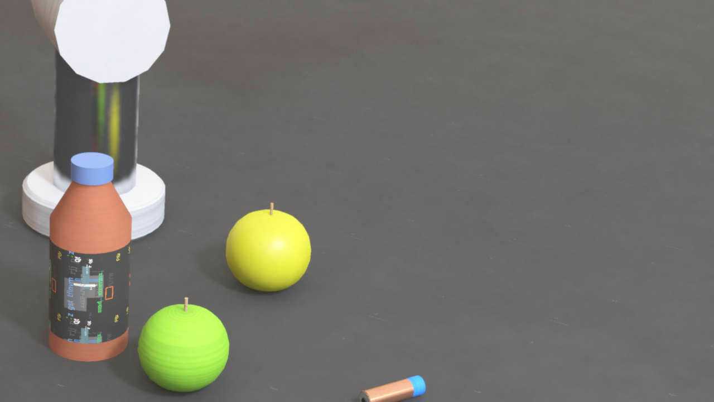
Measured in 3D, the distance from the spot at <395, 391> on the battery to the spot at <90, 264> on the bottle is 237 millimeters.
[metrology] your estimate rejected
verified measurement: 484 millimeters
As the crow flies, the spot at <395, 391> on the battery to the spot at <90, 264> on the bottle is 484 millimeters.
